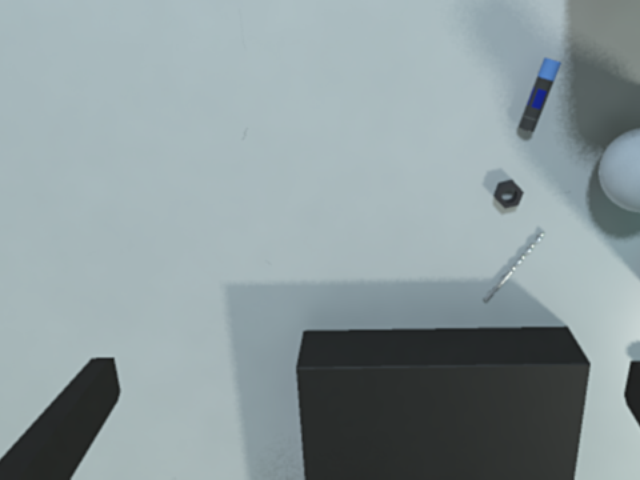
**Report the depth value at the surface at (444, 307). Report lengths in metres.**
0.421 m, roughly.

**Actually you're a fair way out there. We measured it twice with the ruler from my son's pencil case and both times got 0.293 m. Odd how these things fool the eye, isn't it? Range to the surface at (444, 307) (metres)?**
According to the information above, 0.293 m.

